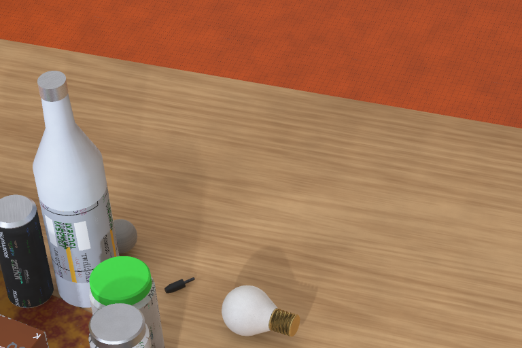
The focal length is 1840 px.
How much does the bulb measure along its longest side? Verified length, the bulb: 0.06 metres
It's 0.06 metres, as stated.
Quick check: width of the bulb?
0.04 metres wide.
